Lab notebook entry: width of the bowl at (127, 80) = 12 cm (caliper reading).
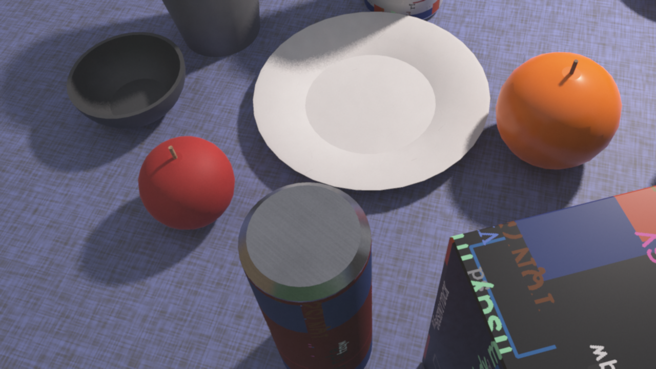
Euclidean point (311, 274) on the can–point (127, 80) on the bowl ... 42.6 cm
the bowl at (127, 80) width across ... 12 cm
